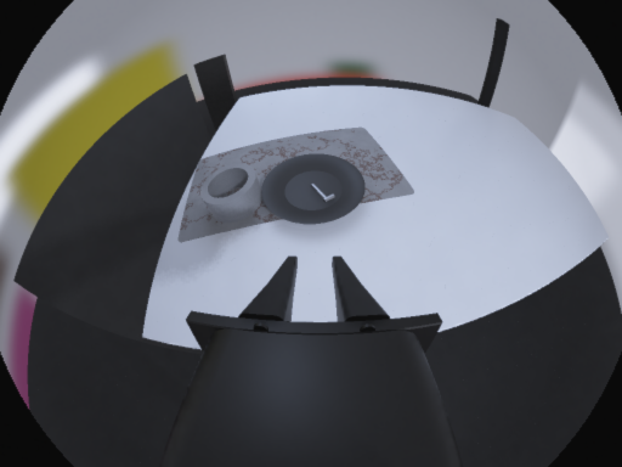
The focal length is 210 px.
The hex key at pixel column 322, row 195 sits 34 centimeters from the camera.
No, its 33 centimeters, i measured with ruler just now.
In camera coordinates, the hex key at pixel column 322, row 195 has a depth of 33 centimeters.
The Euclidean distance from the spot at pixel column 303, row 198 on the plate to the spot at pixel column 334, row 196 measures 5.2 centimeters.
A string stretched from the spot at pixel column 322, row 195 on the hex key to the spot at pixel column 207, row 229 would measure 20.3 centimeters.
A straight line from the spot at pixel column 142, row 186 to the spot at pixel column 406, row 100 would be 95.6 centimeters long.
